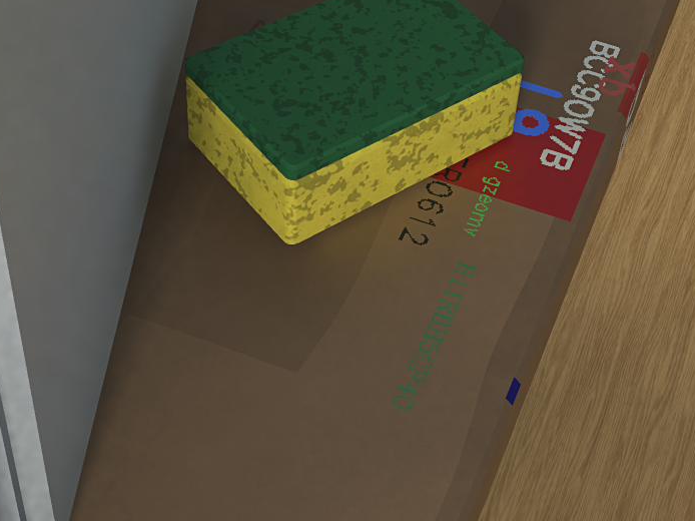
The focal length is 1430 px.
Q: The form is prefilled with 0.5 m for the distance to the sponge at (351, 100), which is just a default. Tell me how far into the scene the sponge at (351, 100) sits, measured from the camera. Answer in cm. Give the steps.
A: Actual span ≈ 6.4 cm
Opposite edges: (311, 7), (403, 189)
Apparent span = √((403 - 311)² + (189 - 7)²) = 204 px
Distance from the camera = focal length · actual span / apparent span = 1430 · 6.4 / 204 = 44.9 cm
